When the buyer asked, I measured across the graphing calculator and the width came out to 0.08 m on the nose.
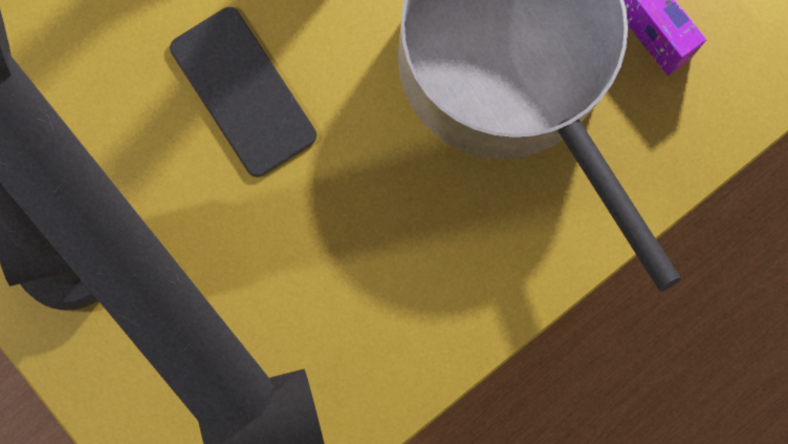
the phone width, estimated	0.07 m.
